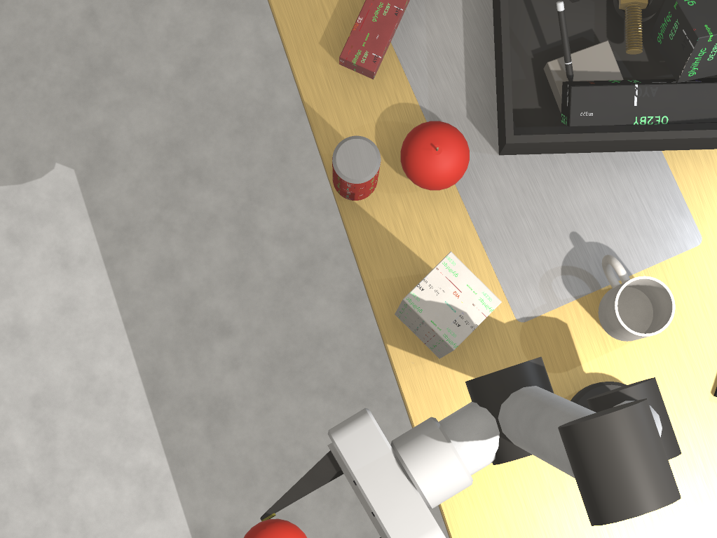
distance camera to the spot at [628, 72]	175 cm
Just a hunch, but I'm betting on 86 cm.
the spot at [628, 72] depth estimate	175 cm
